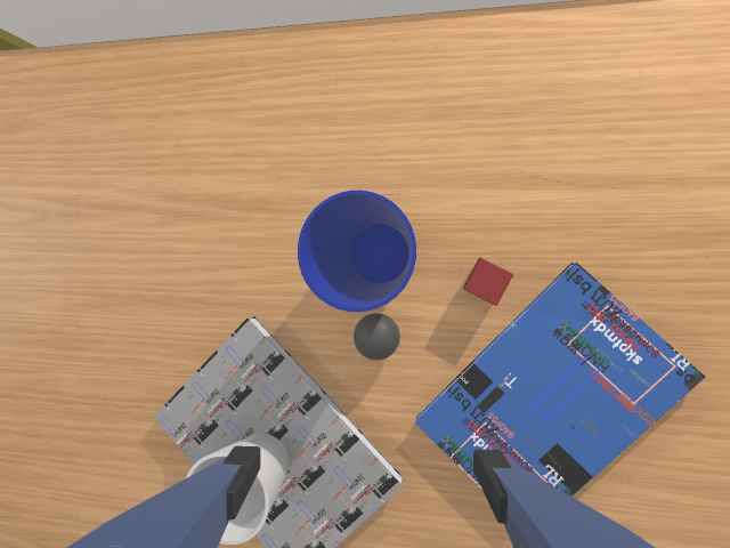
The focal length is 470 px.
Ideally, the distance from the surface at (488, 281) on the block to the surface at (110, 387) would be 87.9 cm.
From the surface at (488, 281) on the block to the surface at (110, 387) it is 41.4 cm.
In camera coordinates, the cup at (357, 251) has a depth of 45.2 cm.
